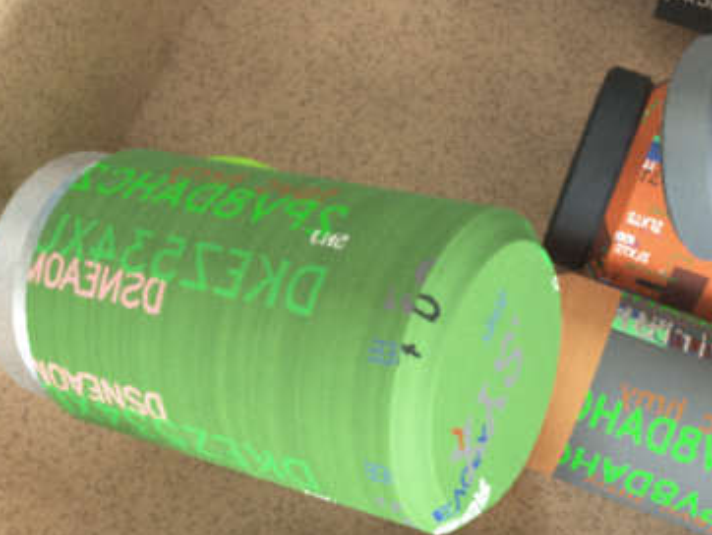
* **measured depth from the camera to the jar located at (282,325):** 26 centimeters
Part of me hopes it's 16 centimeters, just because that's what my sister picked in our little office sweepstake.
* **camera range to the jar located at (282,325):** 26 centimeters
